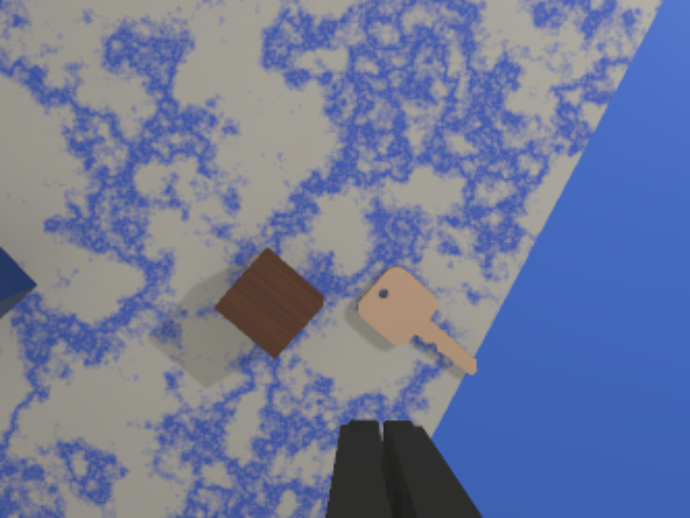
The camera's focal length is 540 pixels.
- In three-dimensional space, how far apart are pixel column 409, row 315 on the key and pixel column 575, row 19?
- About 13.3 centimetres.
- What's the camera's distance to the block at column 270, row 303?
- About 20.1 centimetres.
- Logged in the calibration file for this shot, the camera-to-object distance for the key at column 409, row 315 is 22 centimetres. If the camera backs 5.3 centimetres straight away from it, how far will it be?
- 27.3 centimetres.
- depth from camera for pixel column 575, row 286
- About 22.3 centimetres.
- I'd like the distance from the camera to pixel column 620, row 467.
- About 23.8 centimetres.
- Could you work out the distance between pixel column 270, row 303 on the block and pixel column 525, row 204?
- About 10.9 centimetres.
